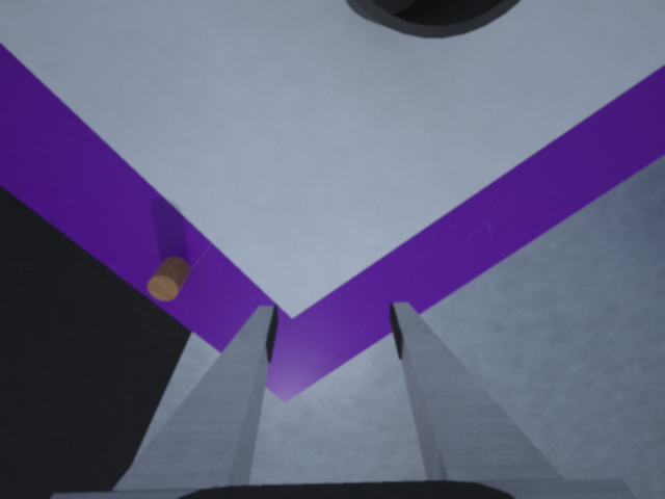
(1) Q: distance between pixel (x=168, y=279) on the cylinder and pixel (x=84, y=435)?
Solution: 340 mm
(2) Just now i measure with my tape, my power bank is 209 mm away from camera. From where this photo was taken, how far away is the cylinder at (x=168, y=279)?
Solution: 233 mm
